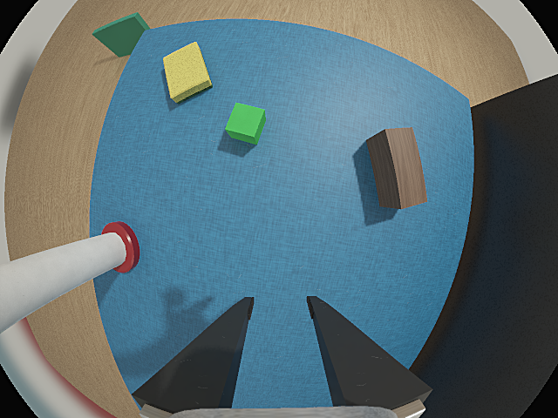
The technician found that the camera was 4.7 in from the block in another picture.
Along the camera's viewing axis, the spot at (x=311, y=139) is 10.5 in out.
